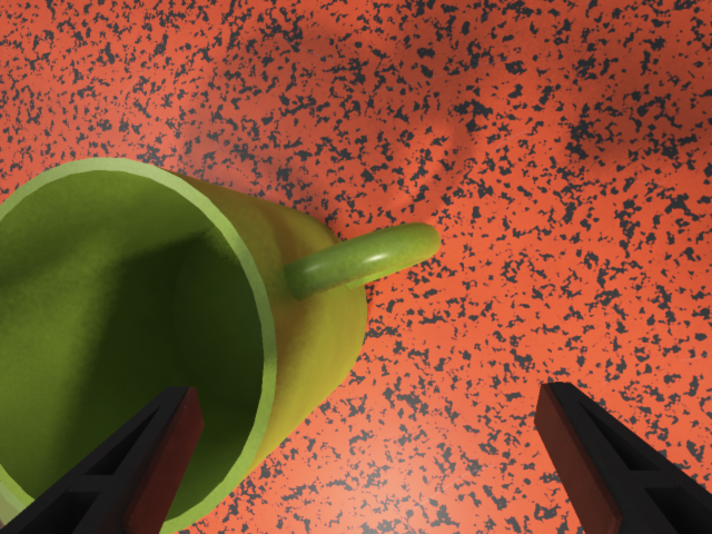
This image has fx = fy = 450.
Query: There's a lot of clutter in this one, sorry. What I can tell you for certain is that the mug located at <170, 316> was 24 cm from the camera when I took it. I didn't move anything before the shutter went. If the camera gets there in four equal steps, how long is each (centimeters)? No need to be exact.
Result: 6 cm
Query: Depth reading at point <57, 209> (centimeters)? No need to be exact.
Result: 15 cm
